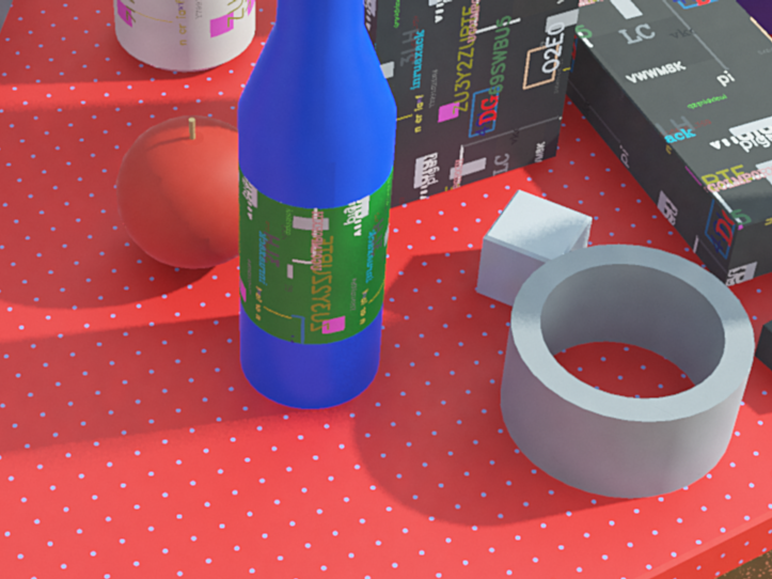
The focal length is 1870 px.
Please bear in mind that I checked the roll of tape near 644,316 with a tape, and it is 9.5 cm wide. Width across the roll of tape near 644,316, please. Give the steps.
Actual span: about 9.5 cm (given)
There's nothing to calculate: the width is 9.5 cm.
